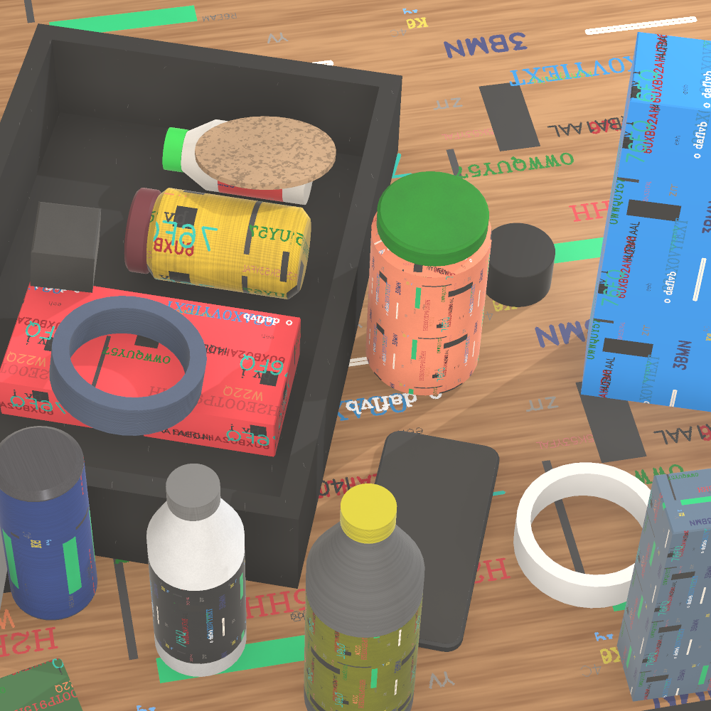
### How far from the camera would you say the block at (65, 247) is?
It's 1.48 metres away.

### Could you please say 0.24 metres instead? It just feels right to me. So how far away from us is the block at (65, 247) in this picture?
It's about 1.48 metres away.

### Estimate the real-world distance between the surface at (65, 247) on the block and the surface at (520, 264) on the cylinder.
I get 0.31 metres.

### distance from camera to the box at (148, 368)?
The depth is 1.47 metres.

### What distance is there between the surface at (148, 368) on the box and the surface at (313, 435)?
Straight line: 0.14 metres.

